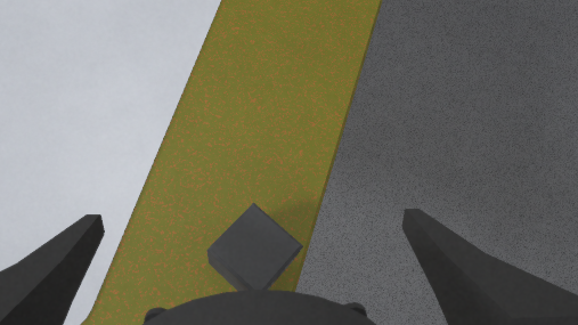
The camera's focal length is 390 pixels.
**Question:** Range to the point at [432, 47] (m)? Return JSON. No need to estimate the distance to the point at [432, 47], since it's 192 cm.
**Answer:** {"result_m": 1.92}

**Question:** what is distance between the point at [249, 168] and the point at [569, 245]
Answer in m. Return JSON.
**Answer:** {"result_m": 1.689}

